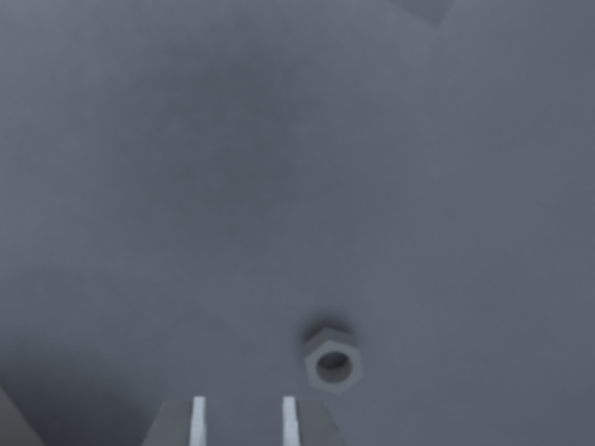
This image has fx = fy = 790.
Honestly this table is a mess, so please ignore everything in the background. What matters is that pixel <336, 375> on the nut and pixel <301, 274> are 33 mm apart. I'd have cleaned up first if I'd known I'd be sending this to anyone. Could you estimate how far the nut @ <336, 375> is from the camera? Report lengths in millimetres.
237

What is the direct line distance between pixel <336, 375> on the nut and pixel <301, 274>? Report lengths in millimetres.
33

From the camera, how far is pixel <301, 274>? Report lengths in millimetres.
230

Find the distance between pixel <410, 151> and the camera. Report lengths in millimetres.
221

